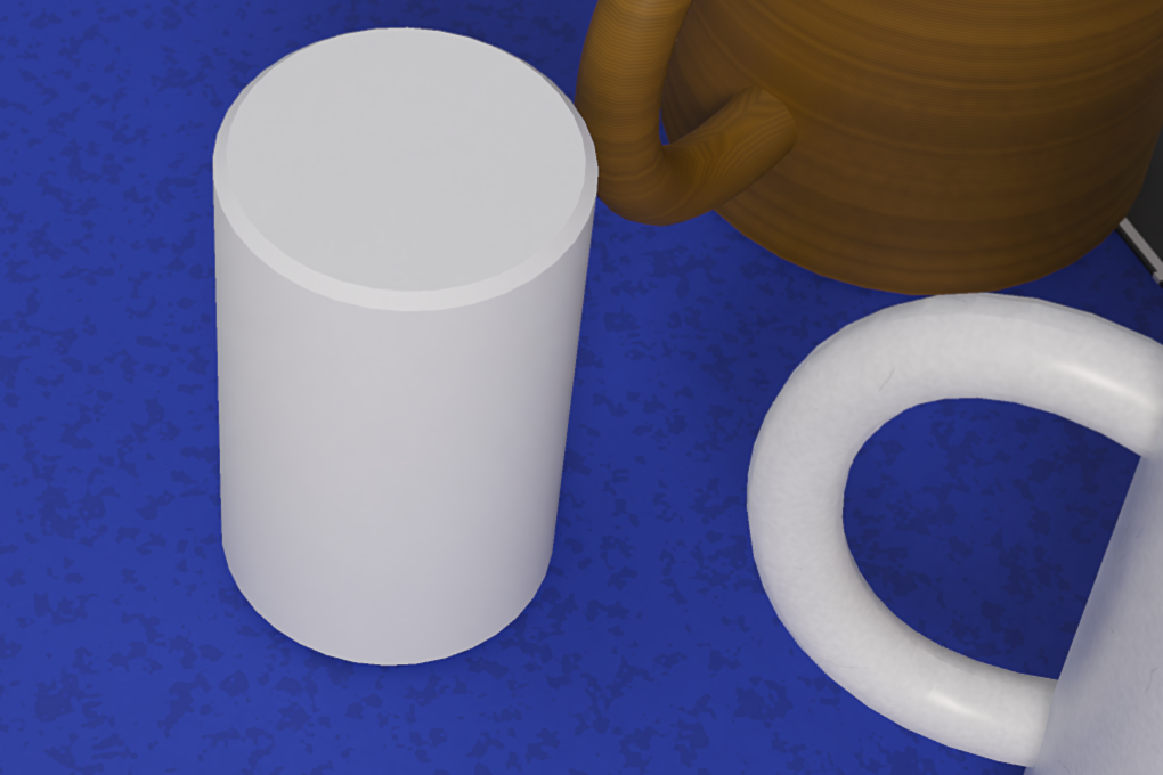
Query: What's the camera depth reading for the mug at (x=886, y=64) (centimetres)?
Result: 36.1
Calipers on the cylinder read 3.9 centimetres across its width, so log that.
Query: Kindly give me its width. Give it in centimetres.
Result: 3.9
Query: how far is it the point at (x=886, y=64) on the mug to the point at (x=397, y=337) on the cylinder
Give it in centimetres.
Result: 8.8
